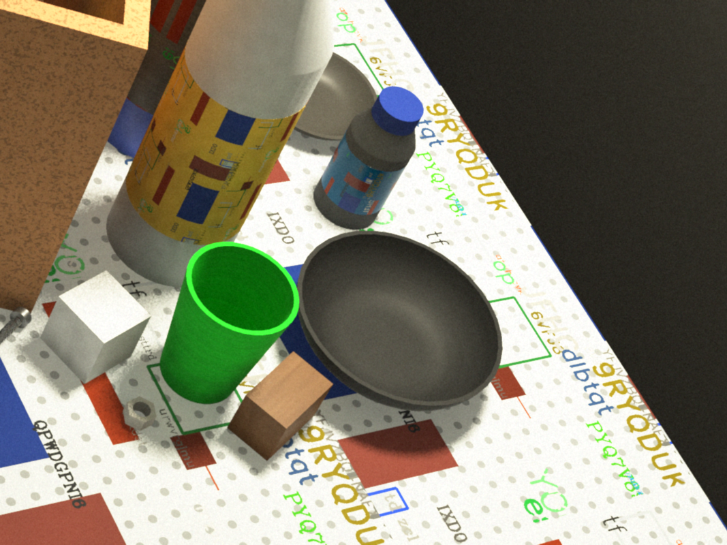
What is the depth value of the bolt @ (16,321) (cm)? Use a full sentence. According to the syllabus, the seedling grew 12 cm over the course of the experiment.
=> The distance between the lens and the bolt @ (16,321) is 129 cm.
